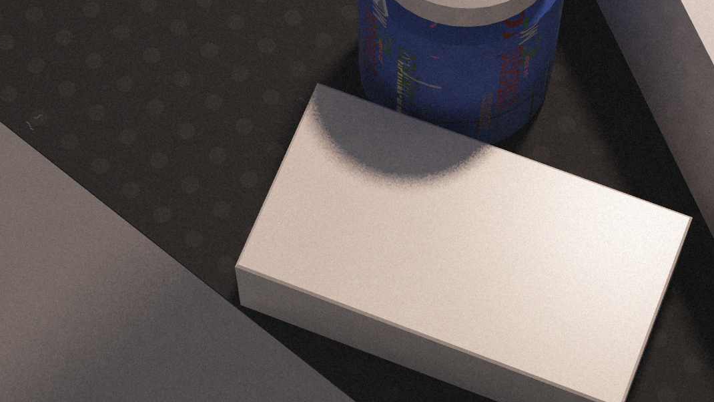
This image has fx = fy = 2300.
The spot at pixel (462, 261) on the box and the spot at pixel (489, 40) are 6.7 cm apart.
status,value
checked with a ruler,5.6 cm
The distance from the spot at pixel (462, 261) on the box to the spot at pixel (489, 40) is 5.6 cm.
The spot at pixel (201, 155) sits 60.3 cm from the camera.
